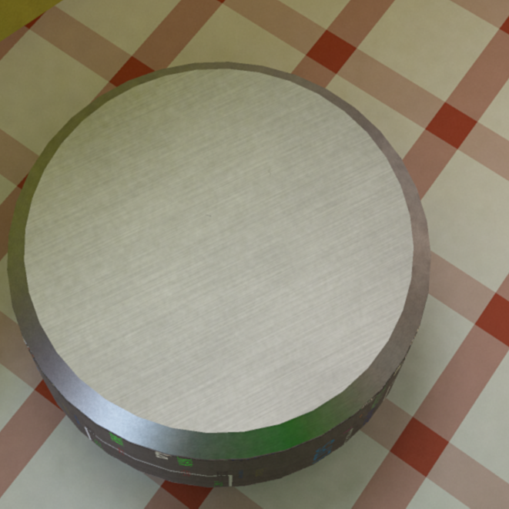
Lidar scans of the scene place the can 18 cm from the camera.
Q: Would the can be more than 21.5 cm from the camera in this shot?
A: nope
